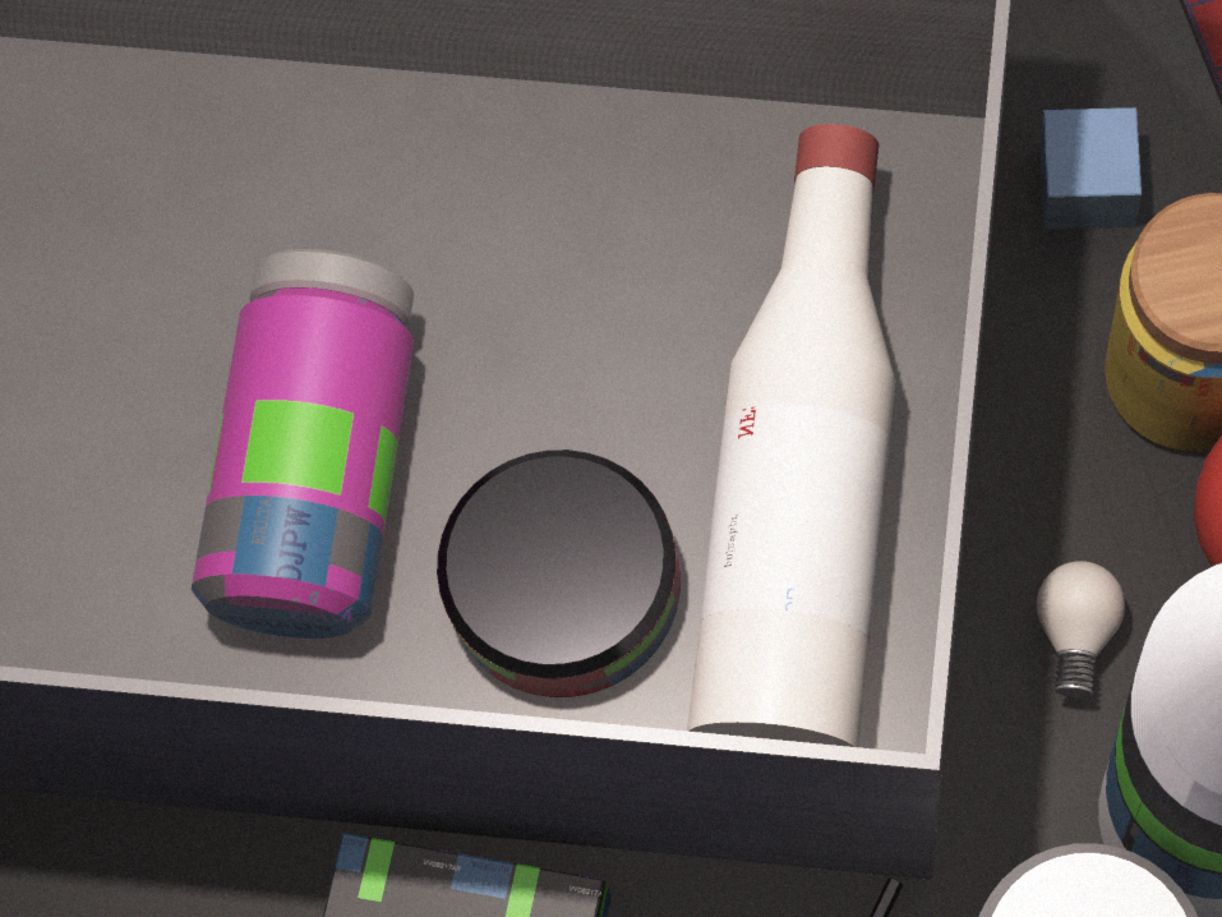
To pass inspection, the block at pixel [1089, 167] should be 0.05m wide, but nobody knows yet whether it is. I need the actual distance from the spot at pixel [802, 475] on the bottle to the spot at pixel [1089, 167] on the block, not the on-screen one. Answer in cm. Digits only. 17.2
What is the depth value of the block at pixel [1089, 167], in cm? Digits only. 108.8
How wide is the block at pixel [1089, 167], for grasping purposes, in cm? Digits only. 3.6
